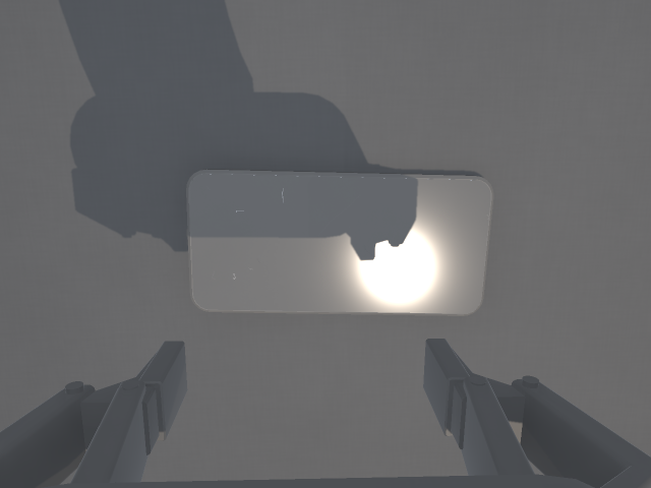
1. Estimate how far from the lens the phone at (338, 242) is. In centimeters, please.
Approx. 25.4 centimeters.
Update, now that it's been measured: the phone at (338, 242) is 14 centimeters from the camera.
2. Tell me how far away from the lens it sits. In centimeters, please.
14 centimeters.
